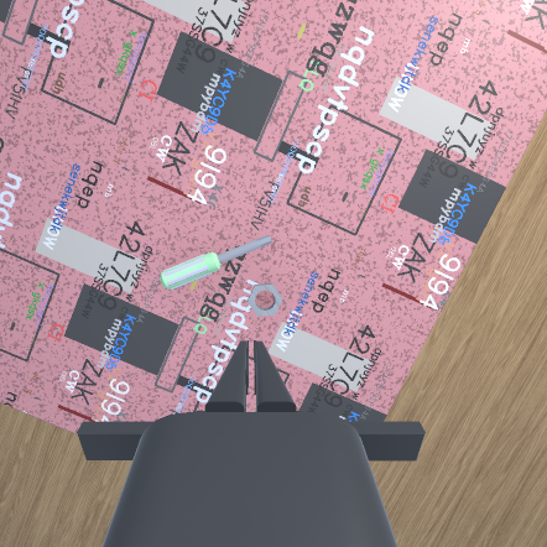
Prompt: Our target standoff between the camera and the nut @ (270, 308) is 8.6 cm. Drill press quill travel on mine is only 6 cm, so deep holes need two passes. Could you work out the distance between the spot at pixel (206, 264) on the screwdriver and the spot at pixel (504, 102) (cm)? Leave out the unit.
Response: 27.2

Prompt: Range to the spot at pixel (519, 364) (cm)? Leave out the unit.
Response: 127.2

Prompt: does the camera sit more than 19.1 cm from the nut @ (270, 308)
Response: yes

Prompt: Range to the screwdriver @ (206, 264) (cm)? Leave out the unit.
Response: 27.3

